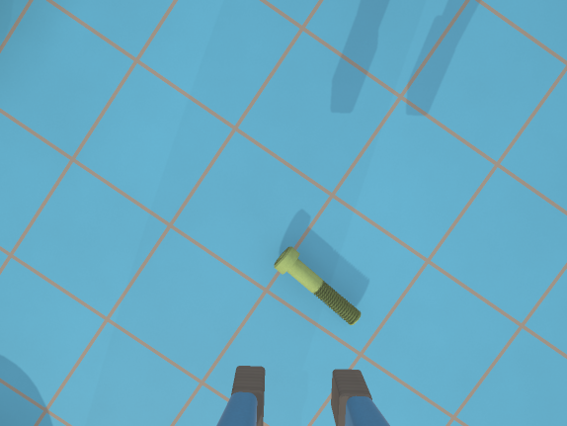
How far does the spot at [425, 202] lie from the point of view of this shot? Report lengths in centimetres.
19.4 cm
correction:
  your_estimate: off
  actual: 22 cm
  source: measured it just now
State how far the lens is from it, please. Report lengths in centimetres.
22 cm
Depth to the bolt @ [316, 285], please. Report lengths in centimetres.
21.1 cm
